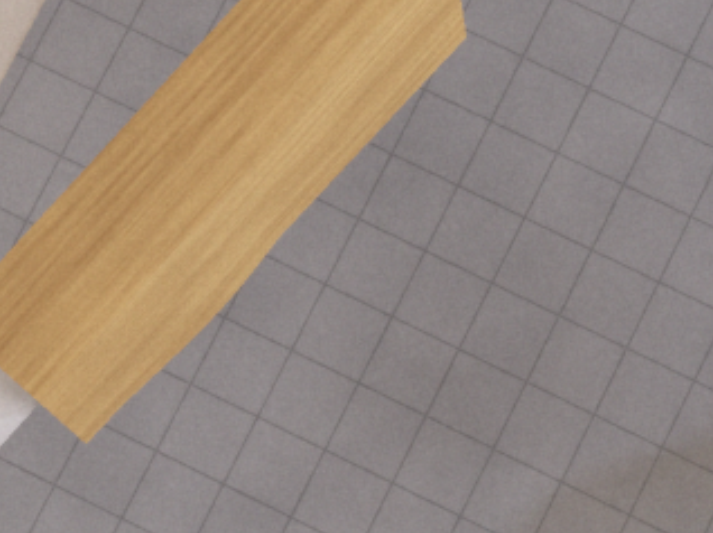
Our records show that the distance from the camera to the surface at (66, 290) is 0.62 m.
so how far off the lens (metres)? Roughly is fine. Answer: That's 0.62 m.
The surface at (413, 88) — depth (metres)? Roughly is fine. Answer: Depth: 0.7 m.
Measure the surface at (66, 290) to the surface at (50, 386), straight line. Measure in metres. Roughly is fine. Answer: It comes to 0.02 m.
